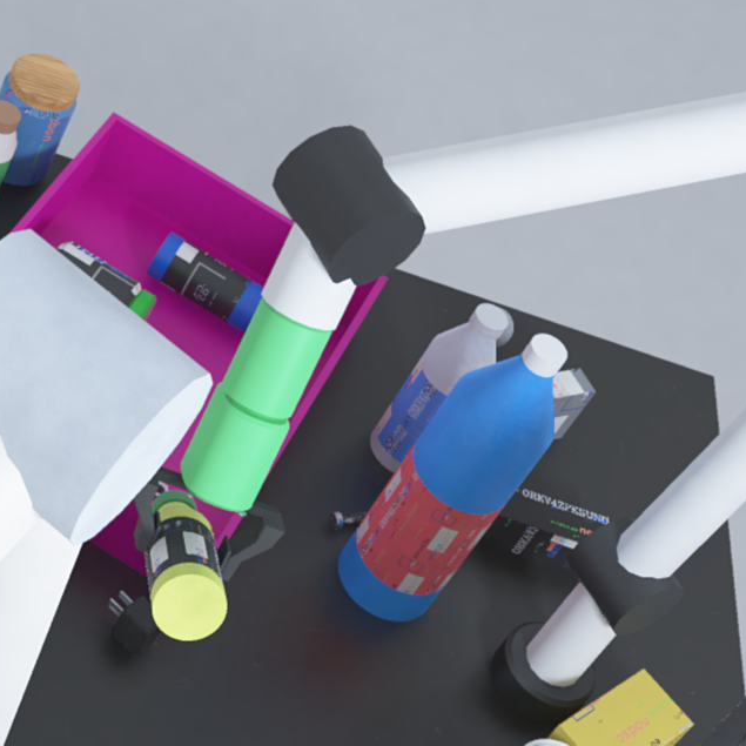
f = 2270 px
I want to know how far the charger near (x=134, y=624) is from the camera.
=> about 1.79 metres
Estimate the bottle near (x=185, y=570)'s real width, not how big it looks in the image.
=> about 0.04 metres
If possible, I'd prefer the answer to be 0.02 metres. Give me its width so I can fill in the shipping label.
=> about 0.04 metres
